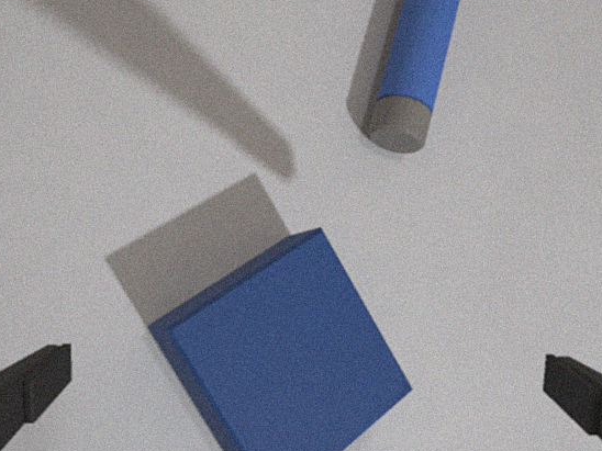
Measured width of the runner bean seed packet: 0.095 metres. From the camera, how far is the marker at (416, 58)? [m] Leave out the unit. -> 0.191
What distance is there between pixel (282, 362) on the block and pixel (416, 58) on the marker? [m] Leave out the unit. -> 0.105
